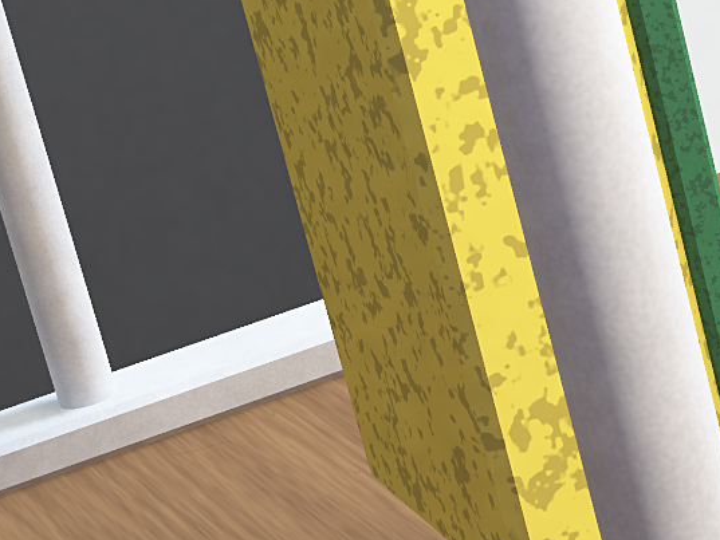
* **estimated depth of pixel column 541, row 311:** 13.9 in
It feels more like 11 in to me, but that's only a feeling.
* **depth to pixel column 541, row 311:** 13.9 in
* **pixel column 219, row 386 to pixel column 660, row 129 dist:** 14.1 in
